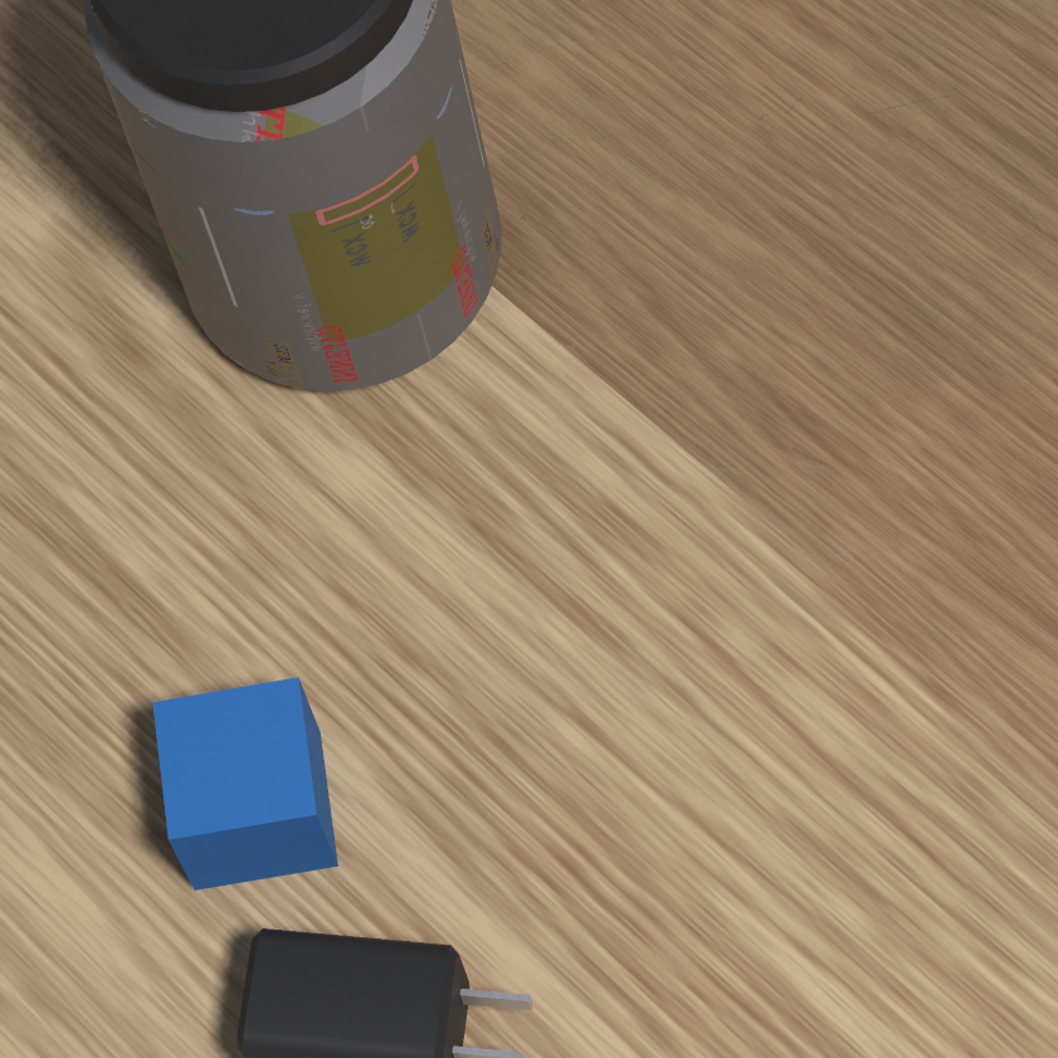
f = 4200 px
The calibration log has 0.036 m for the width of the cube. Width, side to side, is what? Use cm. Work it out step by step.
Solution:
True size = 3.6 cm (from the question)
No estimate is needed, so the answer is 3.6 cm.
